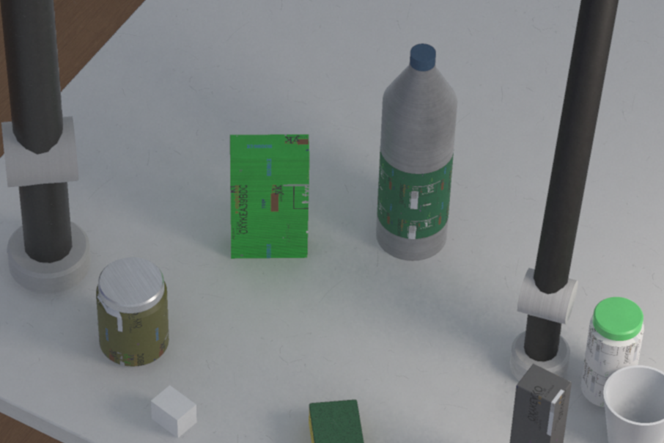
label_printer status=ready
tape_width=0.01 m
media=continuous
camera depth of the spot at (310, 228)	3.28 m.
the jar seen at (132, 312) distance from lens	3.05 m.
